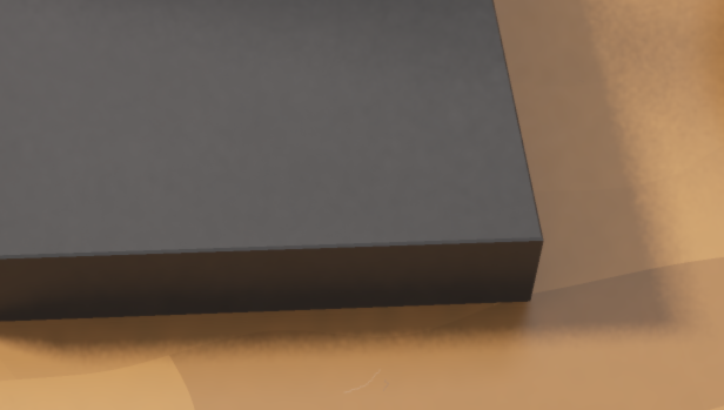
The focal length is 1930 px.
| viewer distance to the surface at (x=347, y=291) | 62.7 centimetres |
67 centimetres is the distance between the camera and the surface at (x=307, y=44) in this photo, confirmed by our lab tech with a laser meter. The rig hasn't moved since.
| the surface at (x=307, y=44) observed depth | 67 centimetres |
